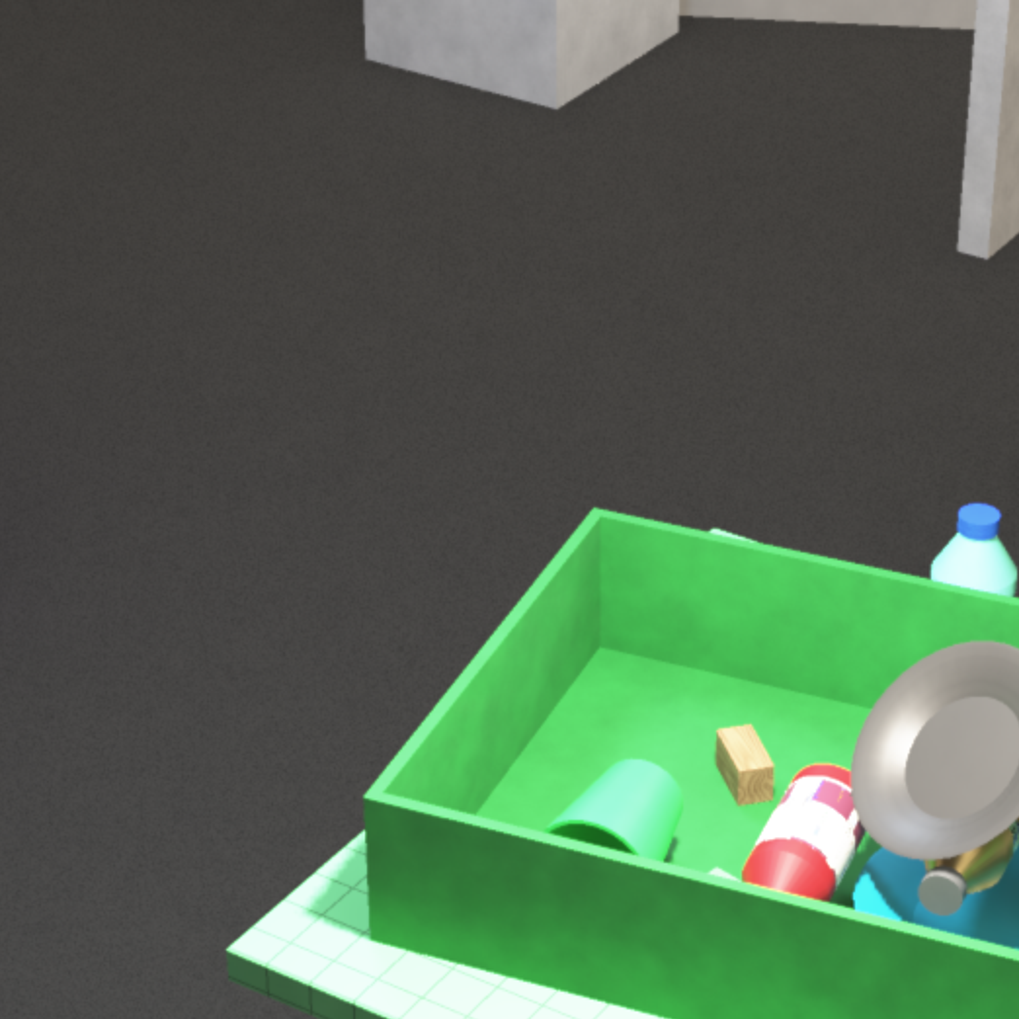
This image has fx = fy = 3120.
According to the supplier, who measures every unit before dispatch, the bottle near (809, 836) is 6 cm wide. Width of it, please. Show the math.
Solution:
Real span ≈ 6.0 cm (given)
So the width is 6.0 cm.
